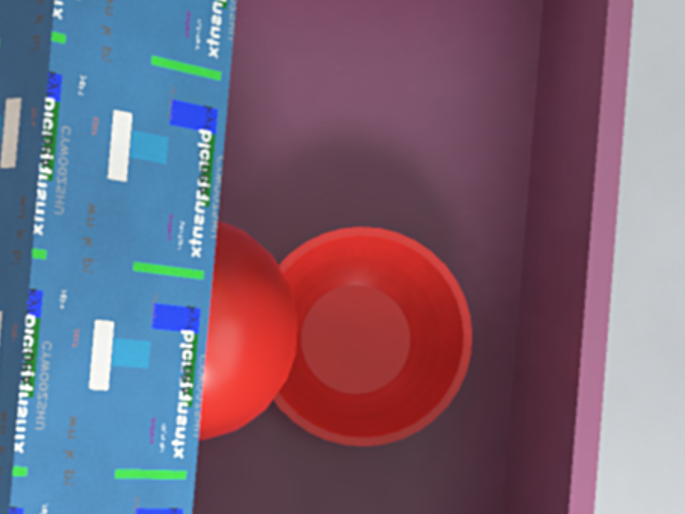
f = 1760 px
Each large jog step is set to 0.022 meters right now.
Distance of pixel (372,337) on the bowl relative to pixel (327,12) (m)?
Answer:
0.127 meters.
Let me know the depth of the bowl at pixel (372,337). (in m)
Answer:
0.673 meters.
